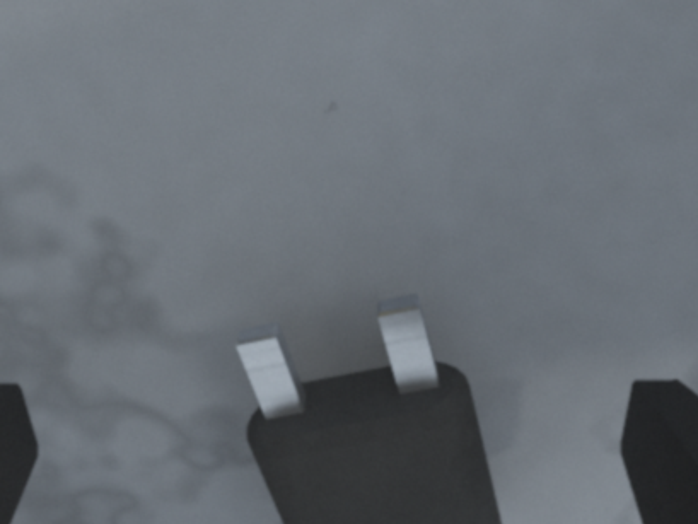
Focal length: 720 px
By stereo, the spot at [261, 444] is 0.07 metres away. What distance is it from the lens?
0.07 metres
